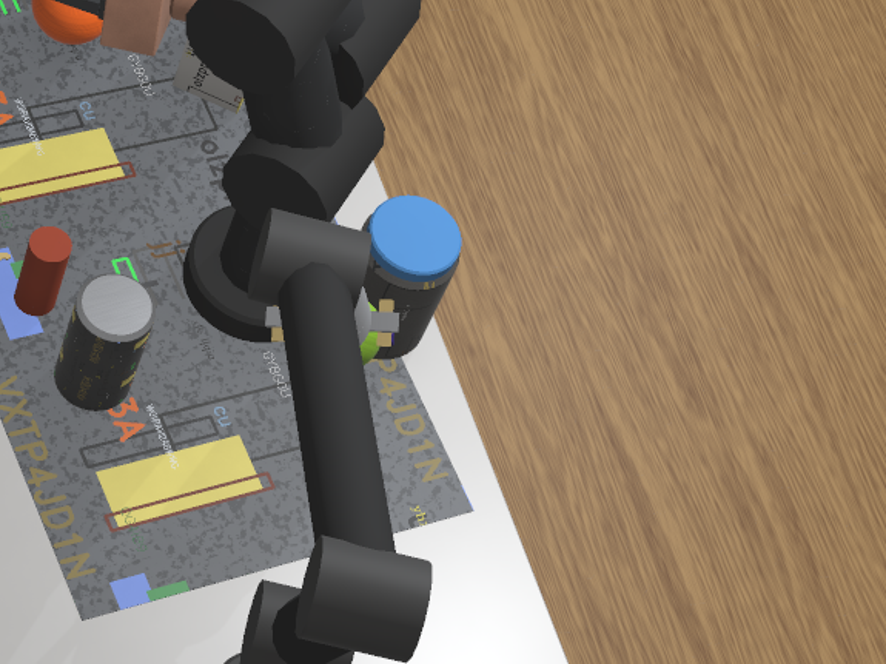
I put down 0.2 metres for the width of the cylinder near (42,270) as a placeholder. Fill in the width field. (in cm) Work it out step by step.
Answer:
Distance ≈ 248.3 cm
Edge pixels: (22, 265), (62, 276)
Apparent size = √((62 - 22)² + (276 - 265)²) = 41 px
Focal length ≈ 2960 px
True size = distance × apparent size / focal length = 248.3 × 41 / 2960 = 3.4 cm
